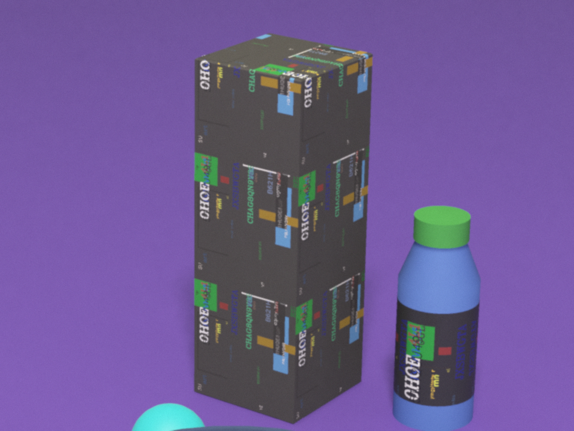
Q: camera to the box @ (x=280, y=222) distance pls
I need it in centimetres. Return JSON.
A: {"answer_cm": 99.6}
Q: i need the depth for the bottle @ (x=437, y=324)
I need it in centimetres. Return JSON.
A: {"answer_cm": 100.4}
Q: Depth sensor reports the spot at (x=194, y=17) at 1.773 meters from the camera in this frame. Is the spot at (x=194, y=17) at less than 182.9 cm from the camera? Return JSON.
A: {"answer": true}
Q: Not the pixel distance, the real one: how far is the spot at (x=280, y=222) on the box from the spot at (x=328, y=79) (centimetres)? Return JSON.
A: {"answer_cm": 7.5}
